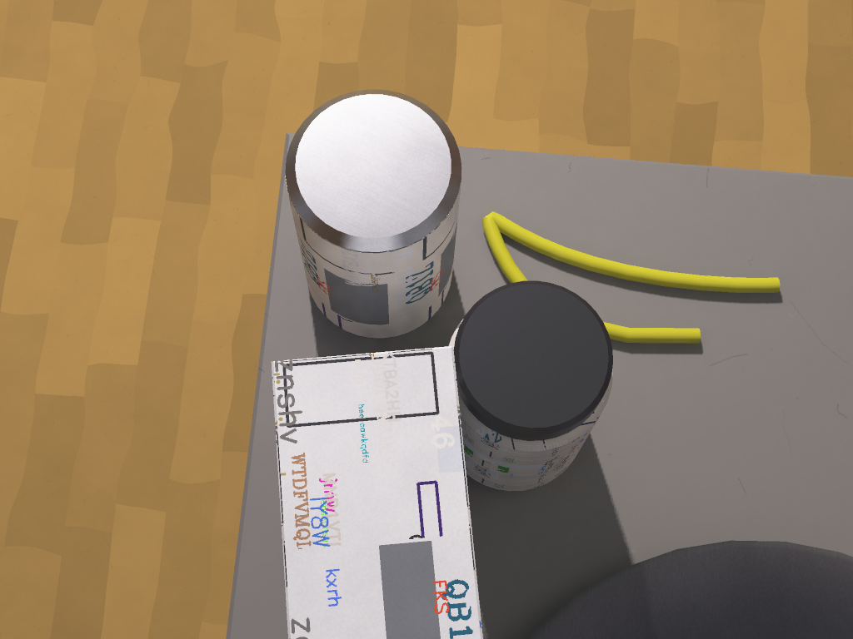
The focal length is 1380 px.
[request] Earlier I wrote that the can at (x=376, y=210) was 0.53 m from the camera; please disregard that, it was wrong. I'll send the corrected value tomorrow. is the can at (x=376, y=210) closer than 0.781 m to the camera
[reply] yes
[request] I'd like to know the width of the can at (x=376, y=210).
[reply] 0.062 m
